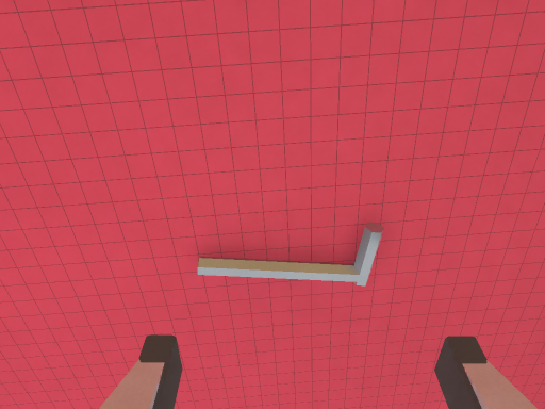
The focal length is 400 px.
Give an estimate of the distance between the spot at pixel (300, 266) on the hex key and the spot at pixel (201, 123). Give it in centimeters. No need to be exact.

roughly 6 centimetres

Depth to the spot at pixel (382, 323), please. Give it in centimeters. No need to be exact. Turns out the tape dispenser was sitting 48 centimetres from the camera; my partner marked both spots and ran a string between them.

roughly 17 centimetres

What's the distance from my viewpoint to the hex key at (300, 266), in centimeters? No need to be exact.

roughly 14 centimetres

